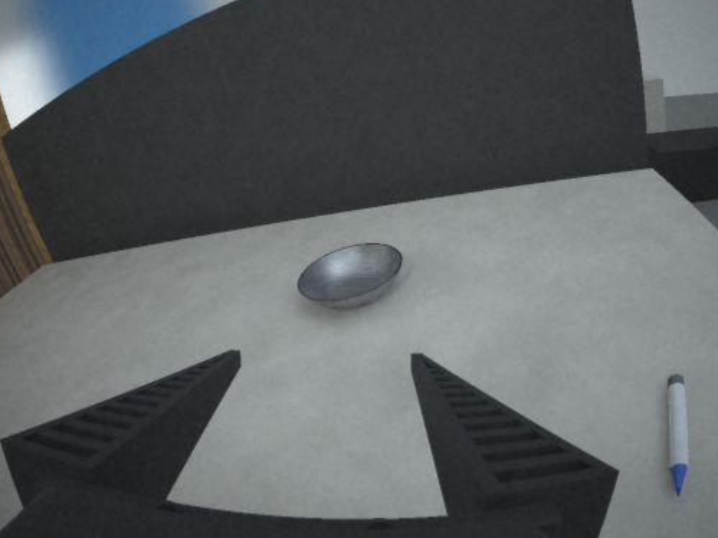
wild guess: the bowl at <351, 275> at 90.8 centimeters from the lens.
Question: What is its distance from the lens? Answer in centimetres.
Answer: about 49.3 centimeters

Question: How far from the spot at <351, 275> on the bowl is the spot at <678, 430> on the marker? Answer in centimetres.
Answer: about 37 centimeters

